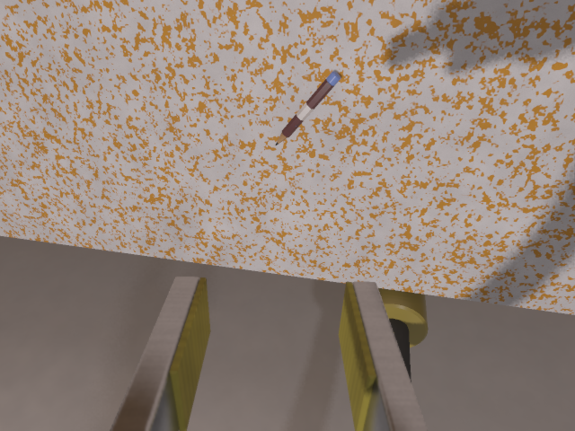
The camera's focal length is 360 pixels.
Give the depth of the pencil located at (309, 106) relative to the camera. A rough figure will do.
36 centimetres
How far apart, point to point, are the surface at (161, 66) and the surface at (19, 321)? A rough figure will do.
76 centimetres
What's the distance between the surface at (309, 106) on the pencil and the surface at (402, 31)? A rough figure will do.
10 centimetres
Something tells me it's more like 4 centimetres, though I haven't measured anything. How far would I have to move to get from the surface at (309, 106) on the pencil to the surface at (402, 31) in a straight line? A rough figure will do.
10 centimetres
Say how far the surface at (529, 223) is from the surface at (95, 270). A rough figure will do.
97 centimetres
